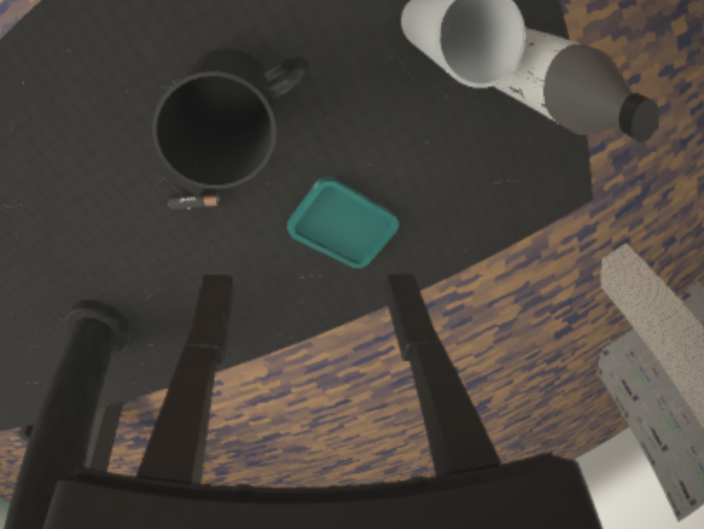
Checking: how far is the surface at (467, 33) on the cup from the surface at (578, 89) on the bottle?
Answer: 12.2 cm
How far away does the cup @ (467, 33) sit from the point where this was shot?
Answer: 31.9 cm
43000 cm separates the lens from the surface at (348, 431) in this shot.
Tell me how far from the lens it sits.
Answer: About 221 cm, going by the photo. Is 43000 cm a typo?
